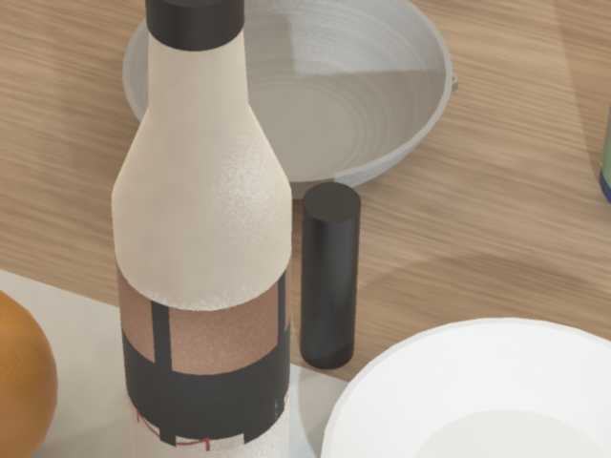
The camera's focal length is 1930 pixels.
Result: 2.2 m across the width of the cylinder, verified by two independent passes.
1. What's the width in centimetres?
I think there's been a mix-up: it looks like 2.2 cm, not 2.2 m.
